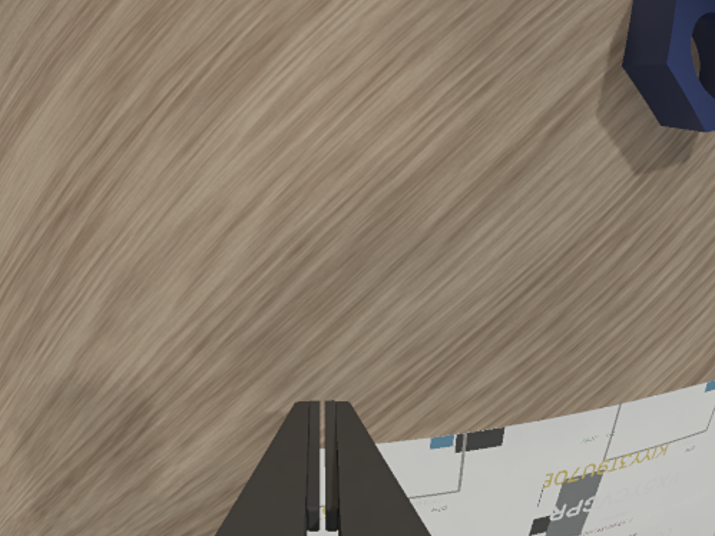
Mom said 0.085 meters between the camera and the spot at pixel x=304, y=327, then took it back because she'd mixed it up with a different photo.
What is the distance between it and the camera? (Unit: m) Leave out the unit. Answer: 0.106
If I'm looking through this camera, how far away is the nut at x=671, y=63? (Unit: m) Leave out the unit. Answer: 0.076
